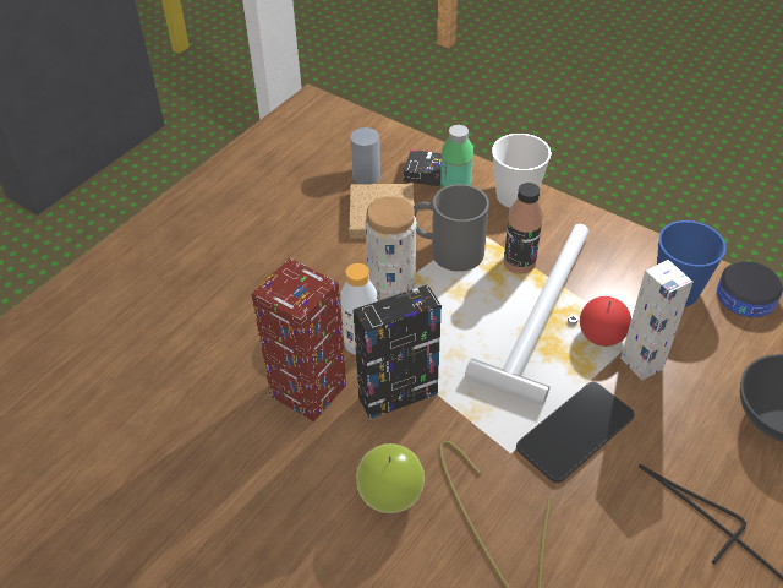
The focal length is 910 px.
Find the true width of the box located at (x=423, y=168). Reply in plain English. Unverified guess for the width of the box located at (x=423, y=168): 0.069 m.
0.056 m

